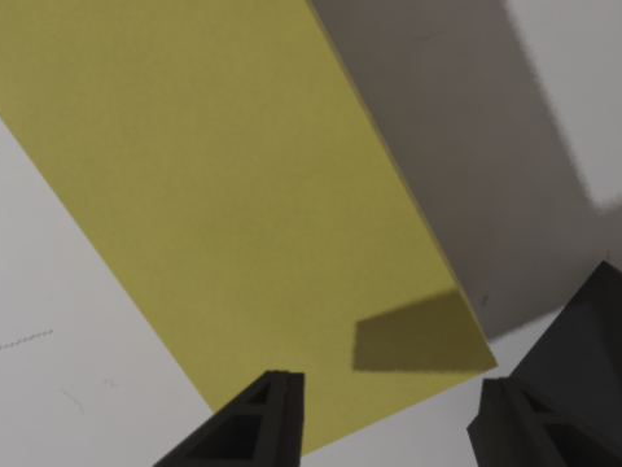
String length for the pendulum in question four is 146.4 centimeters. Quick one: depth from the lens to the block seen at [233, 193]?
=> Roughly 10.1 centimeters
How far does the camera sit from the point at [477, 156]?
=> Roughly 12.6 centimeters
